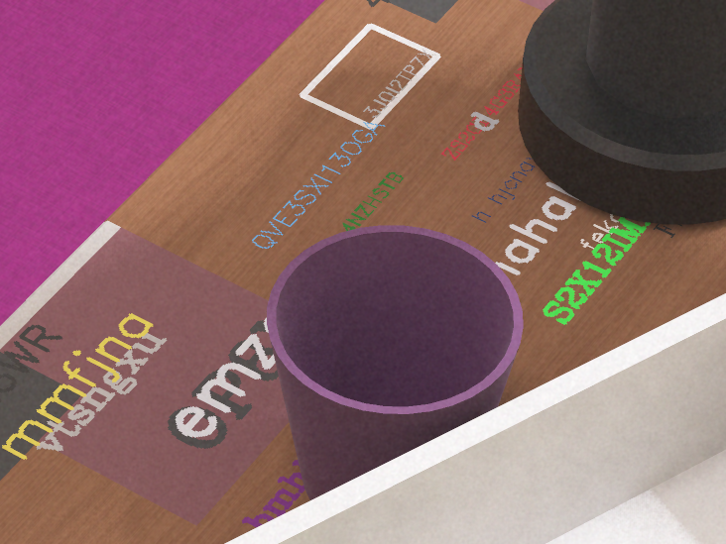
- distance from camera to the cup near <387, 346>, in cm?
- It's 98.5cm away.
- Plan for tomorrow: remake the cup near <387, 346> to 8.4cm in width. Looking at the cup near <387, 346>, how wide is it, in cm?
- 8.2cm or so.
